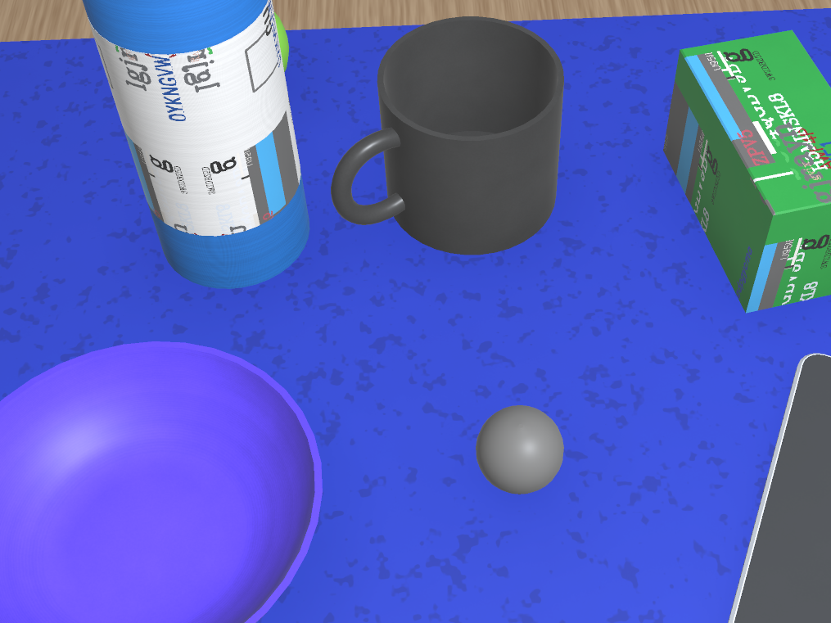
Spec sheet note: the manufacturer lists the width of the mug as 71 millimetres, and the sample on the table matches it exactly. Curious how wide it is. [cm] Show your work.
Actual size = 7.1 cm (your figure)
So the width is 7.1 cm.
